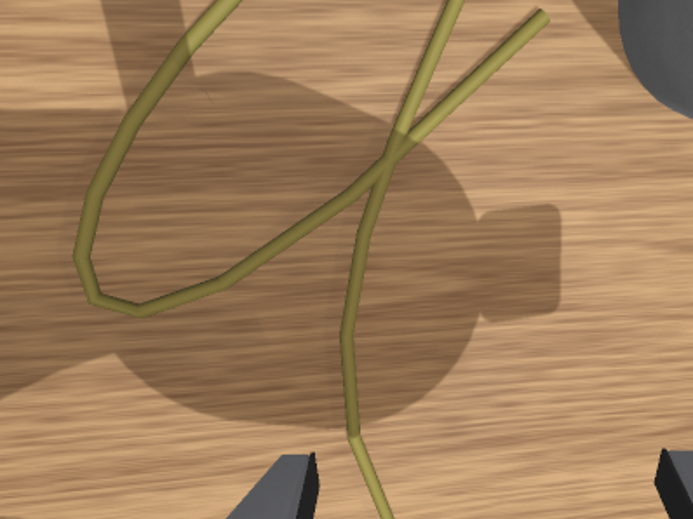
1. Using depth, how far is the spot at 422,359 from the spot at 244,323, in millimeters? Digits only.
51
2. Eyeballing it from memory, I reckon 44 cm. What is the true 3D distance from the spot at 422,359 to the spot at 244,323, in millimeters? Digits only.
51
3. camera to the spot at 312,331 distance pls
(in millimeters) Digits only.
164
